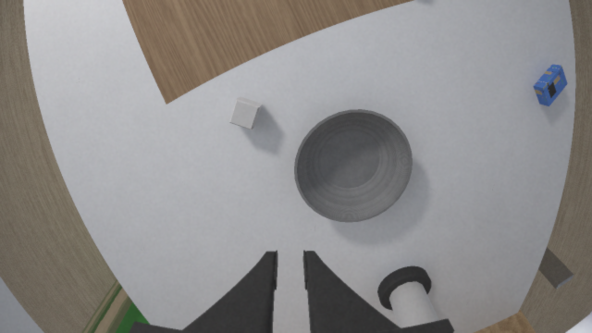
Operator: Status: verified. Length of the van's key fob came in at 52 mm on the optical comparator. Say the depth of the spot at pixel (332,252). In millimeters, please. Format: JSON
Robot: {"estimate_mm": 365}
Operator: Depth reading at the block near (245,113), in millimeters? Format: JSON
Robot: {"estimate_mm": 271}
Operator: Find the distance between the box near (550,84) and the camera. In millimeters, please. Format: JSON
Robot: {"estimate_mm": 246}
